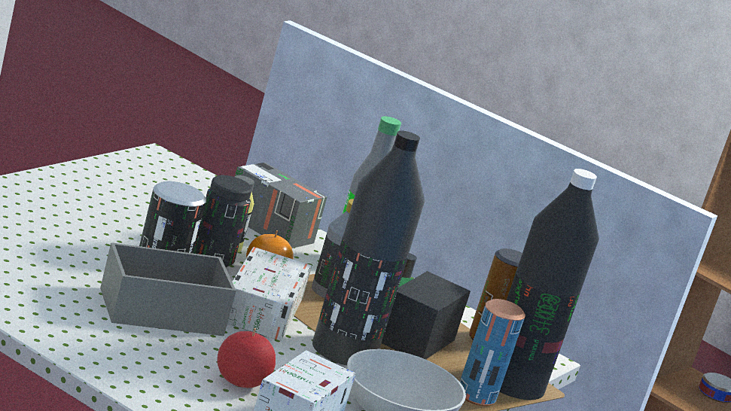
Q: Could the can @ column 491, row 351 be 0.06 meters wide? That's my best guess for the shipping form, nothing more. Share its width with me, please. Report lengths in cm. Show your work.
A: Depth ≈ 233.2 cm
Edges: (471, 346), (510, 358)
Size in pixels = sqrt((510 - 471)^2 + (358 - 346)^2) = 41 px
Focal length ≈ 1820 px
Actual size = depth * size in pixels / focal length = 233.2 * 41 / 1820 = 5.3 cm
